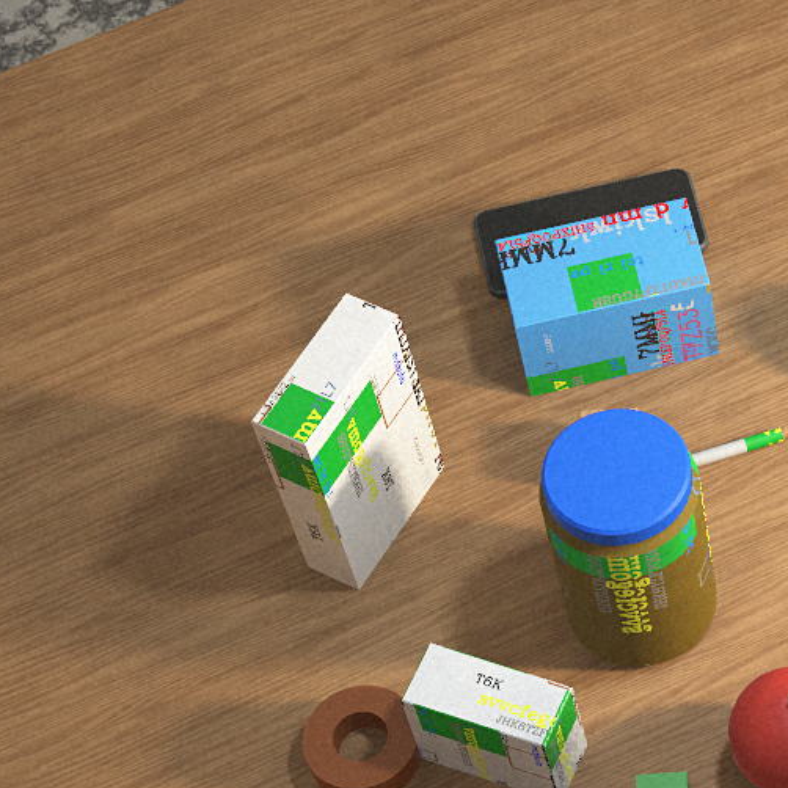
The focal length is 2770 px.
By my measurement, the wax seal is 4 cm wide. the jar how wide approximately 9 cm
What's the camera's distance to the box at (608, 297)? approximately 166 cm
